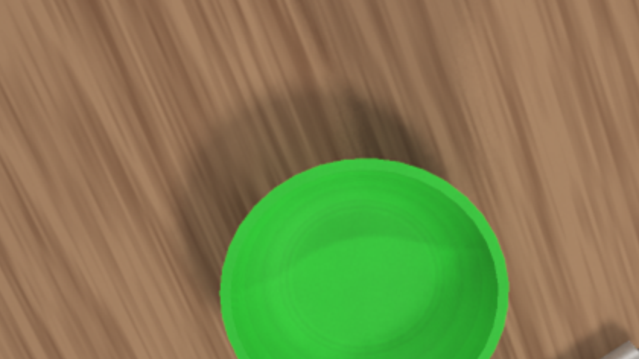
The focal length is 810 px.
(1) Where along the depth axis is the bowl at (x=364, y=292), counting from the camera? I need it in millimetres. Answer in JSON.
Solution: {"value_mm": 249}
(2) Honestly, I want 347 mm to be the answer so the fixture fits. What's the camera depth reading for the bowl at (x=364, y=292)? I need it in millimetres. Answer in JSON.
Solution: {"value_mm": 249}
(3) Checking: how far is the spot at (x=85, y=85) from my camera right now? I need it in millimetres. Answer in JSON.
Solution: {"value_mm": 239}
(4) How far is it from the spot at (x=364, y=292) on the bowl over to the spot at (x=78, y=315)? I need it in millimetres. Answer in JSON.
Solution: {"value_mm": 92}
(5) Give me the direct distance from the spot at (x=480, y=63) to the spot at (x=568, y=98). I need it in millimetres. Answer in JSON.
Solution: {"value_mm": 28}
